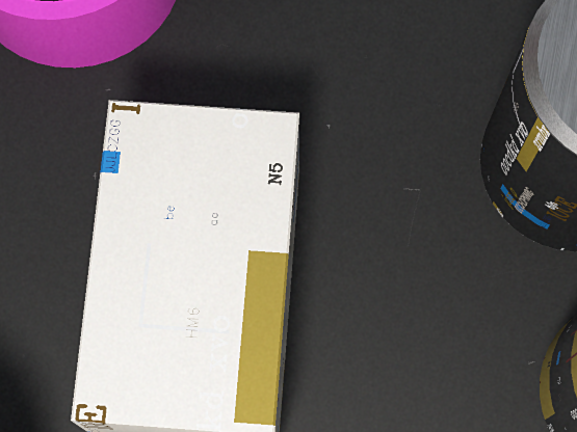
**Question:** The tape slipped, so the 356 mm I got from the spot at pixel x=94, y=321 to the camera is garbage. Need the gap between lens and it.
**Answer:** approx. 432 mm

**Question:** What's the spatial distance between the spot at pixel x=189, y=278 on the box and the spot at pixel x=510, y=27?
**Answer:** approx. 191 mm

